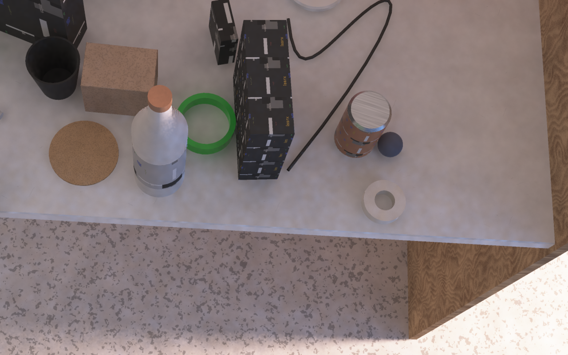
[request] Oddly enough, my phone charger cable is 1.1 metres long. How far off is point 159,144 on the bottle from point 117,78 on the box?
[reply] roughly 0.19 metres
